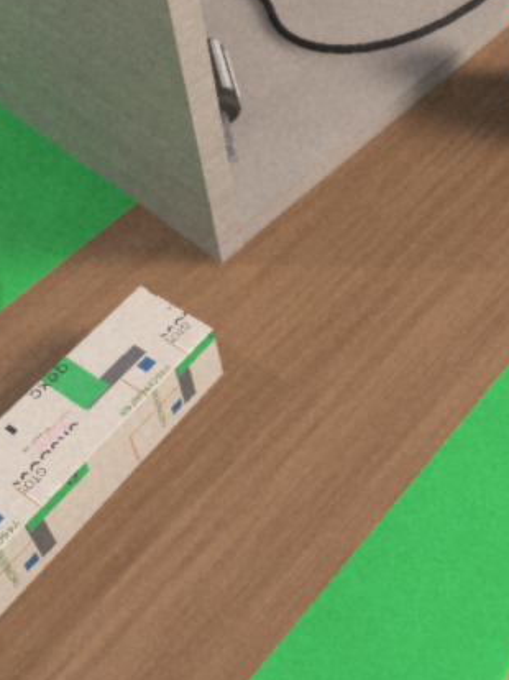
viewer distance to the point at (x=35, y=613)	0.452 meters
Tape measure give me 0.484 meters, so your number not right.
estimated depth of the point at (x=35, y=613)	0.484 meters
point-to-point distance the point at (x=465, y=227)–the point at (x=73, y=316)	0.217 meters
